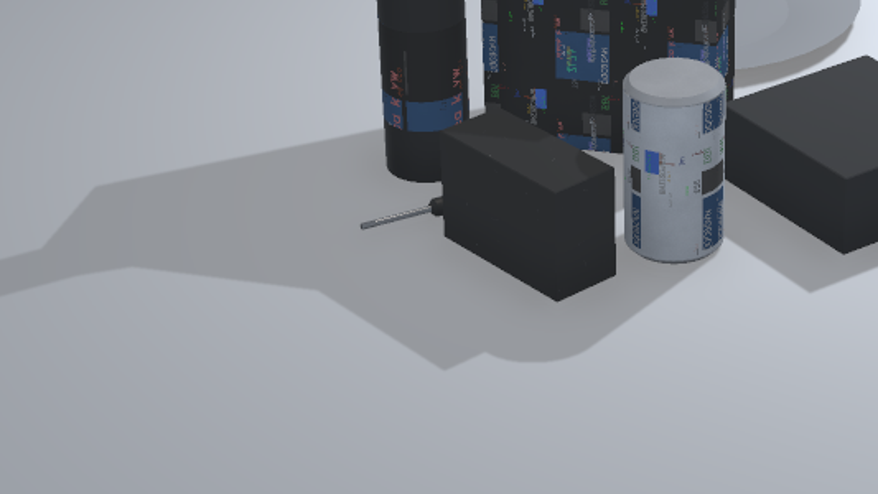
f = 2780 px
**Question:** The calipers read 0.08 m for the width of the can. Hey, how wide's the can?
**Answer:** 0.08 m

